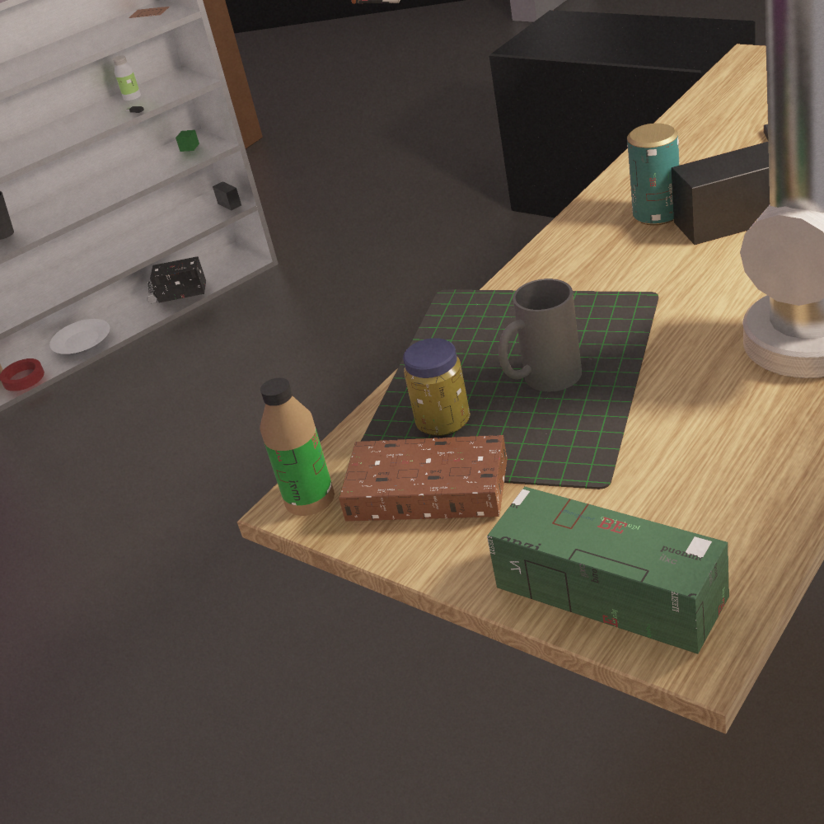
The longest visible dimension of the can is 13 cm.
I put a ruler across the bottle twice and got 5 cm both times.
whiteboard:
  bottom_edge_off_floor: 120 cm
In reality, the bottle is 5 cm wide.
